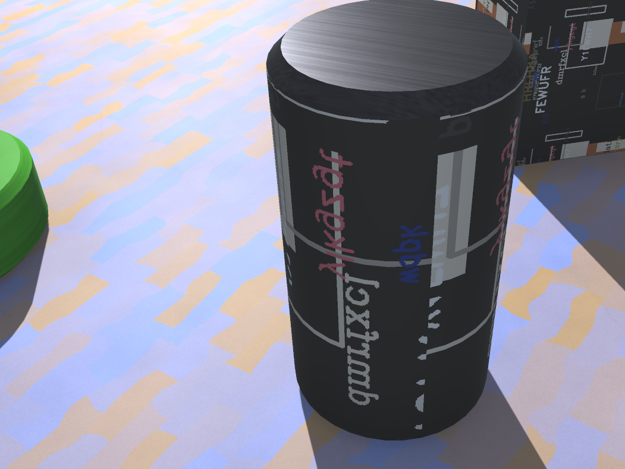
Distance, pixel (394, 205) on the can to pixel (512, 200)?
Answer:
176 mm
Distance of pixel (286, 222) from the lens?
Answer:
208 mm
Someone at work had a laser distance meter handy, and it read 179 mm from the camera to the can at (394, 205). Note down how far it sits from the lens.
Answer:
179 mm
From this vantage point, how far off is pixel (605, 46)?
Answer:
330 mm
